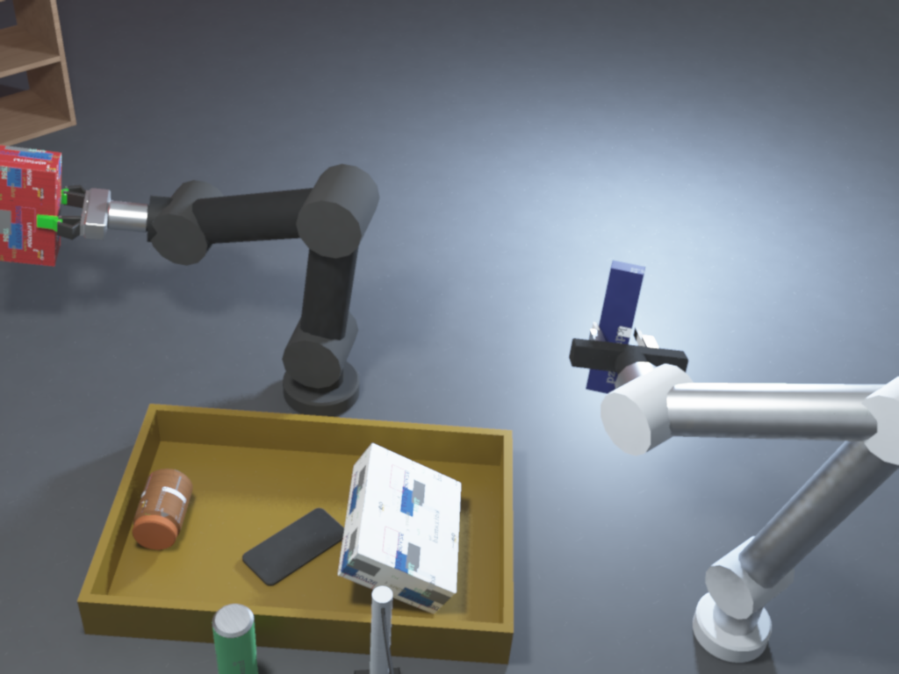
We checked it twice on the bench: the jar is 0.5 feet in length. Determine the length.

0.5 feet.

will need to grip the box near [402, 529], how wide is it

Approx. 0.7 feet.

